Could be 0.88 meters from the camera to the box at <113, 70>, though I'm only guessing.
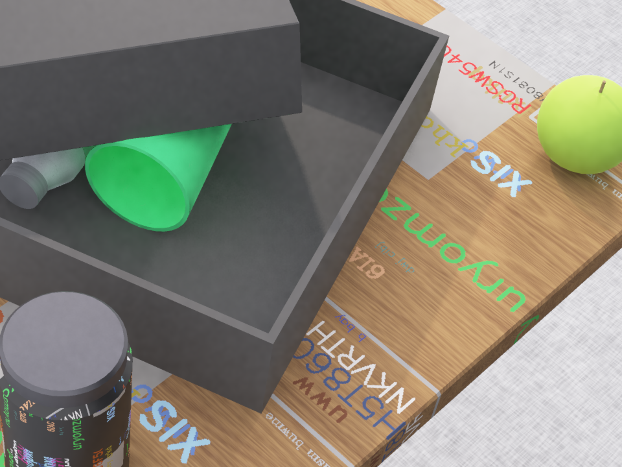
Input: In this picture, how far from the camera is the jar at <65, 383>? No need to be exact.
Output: around 0.7 meters
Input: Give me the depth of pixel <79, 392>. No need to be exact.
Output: around 0.7 meters
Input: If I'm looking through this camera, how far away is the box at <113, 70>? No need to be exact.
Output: around 0.85 meters
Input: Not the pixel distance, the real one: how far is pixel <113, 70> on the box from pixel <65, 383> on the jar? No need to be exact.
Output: around 0.23 meters
